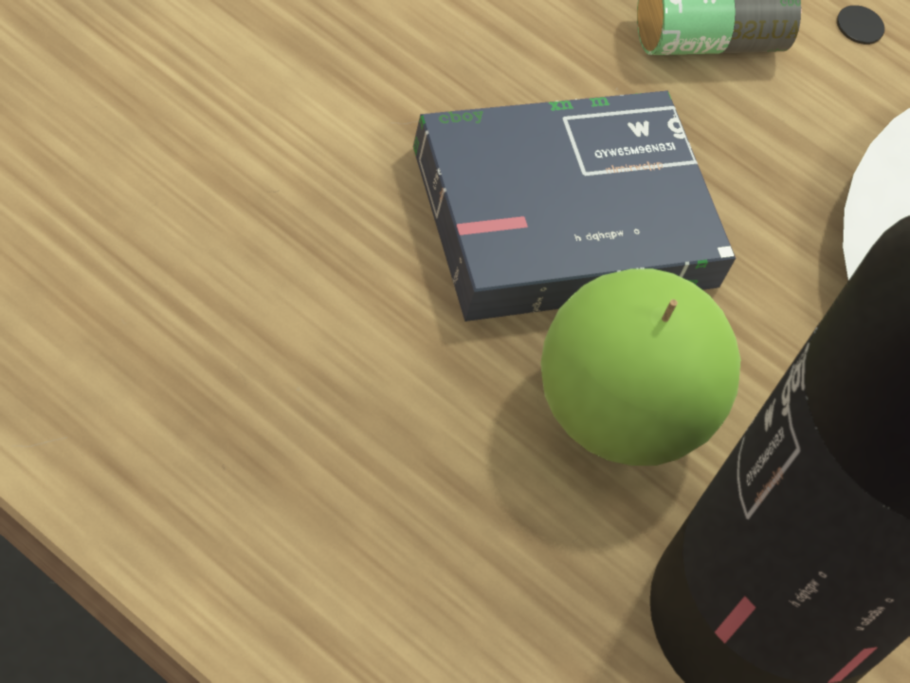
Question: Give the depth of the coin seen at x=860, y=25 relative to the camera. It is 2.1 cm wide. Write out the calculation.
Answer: Physical size: about 2.1 cm (from the question)
Edges: (839, 14), (882, 36)
Size in the image = sqrt((882 - 839)^2 + (36 - 14)^2) = 48 px
Focal length: about 1560 px
Depth = focal length * physical size / size in the image = 1560 * 2.1 / 48 = 68.2 cm
